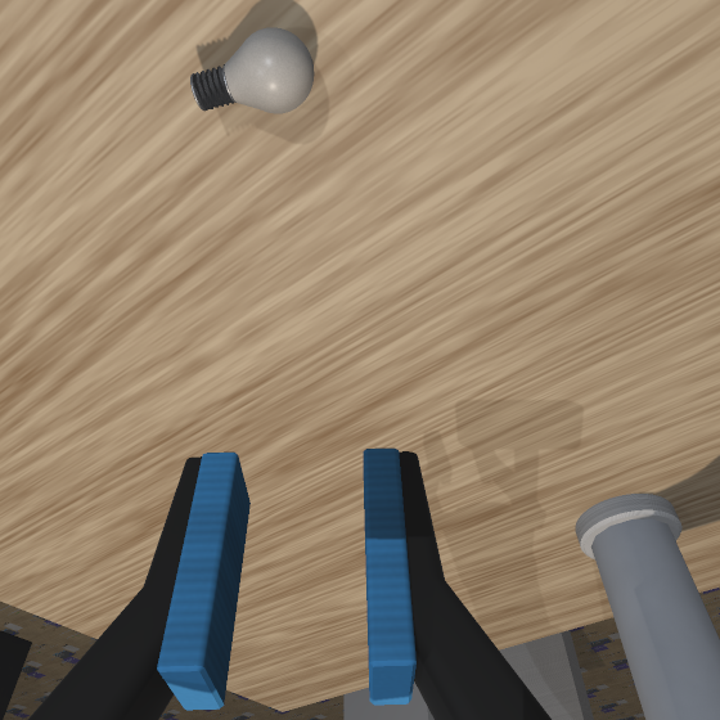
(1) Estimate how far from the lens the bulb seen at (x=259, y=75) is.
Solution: Close to 0.258 m.
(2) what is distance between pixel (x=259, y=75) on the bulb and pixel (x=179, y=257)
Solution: I'd say 0.135 m.
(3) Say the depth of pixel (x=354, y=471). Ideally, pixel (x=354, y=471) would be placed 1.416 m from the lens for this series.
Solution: It's roughly 0.504 m from the lens.
